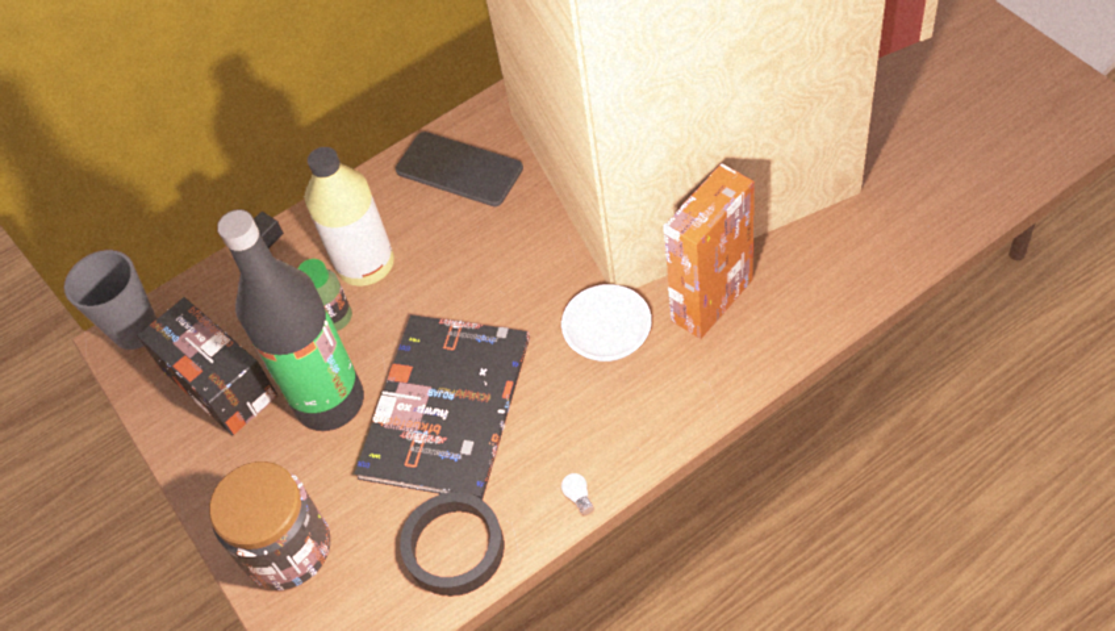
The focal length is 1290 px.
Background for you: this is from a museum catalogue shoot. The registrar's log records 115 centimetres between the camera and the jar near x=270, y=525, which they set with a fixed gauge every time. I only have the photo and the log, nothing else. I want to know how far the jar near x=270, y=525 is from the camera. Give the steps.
Depth ≈ 115.0 cm (from the question)
No estimate is needed, so the answer is 115.0 cm.
